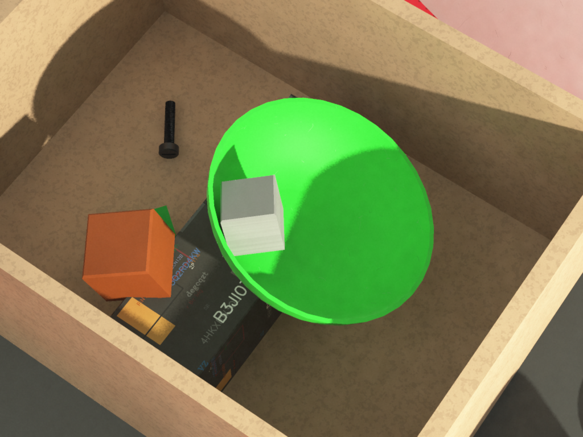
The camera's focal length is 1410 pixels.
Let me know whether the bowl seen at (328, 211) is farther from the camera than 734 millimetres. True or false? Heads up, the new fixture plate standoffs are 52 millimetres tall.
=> True.
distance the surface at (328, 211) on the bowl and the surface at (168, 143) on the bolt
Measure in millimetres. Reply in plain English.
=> The straight-line distance between the surface at (328, 211) on the bowl and the surface at (168, 143) on the bolt is 161 millimetres.
